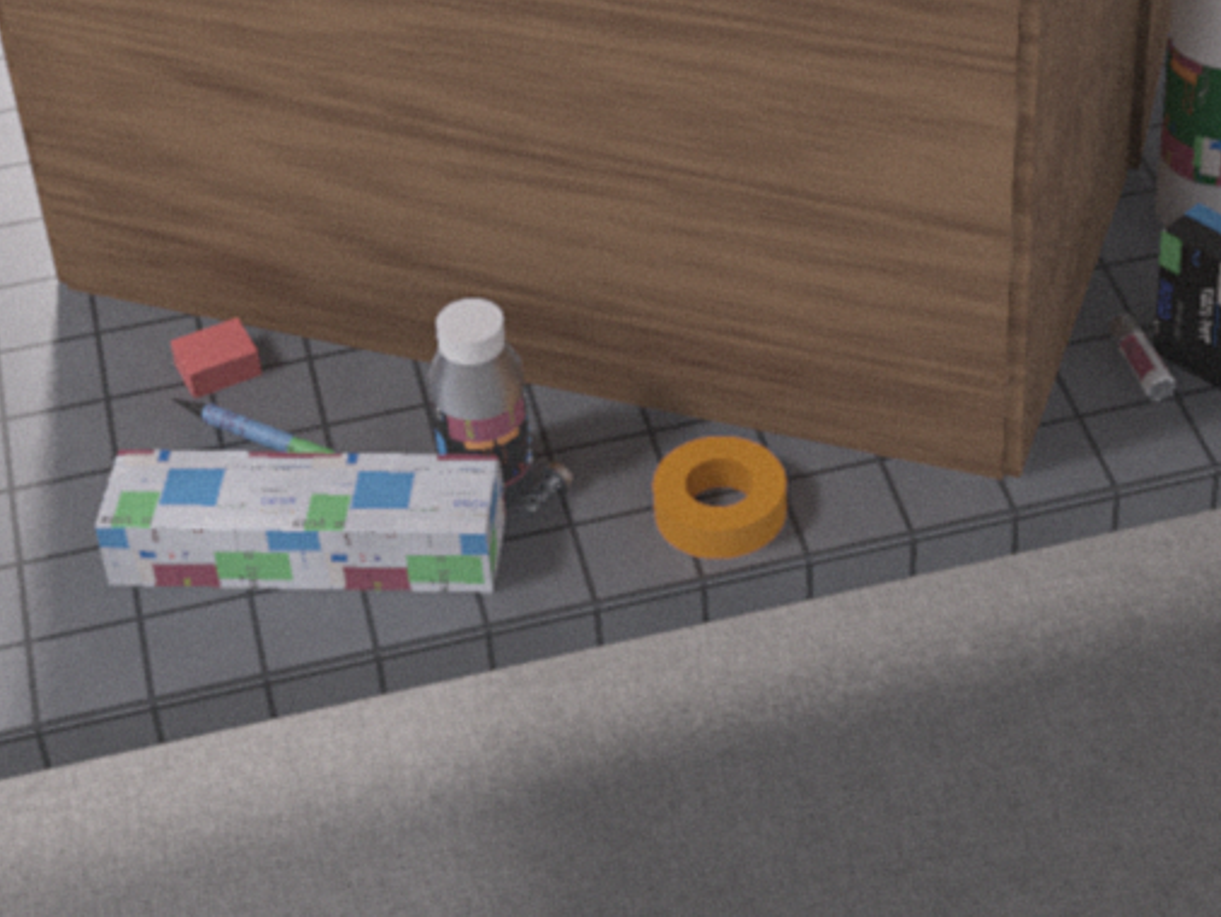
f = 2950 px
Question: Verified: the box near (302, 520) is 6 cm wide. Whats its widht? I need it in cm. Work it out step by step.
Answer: Actual span = 6.0 cm (as stated)
So the width is 6.0 cm.
